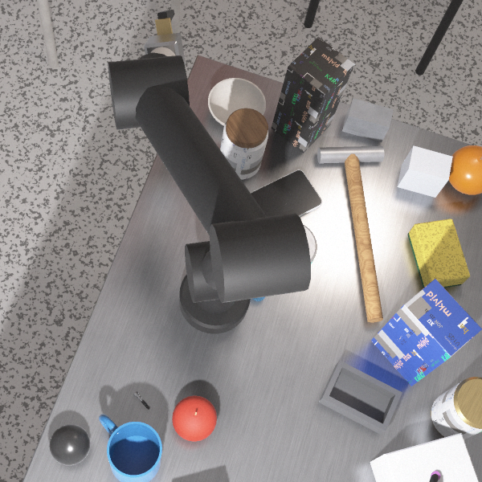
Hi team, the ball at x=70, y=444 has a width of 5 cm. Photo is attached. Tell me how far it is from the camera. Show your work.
True size = 5.0 cm, as given
Edge pixels: (55, 458), (84, 429)
Size in pixels = √((84 - 55)² + (458 - 429)²) = 41 px
Focal length ≈ 830 px
Distance from the camera = focal length · true size / size in pixels = 830 · 5.0 / 41 = 101.2 cm
